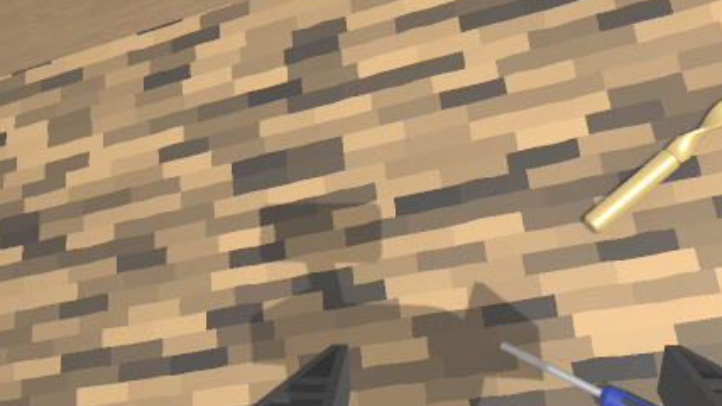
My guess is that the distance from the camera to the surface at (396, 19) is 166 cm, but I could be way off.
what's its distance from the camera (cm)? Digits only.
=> 41
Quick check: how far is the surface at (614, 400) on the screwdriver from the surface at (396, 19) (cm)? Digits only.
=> 28
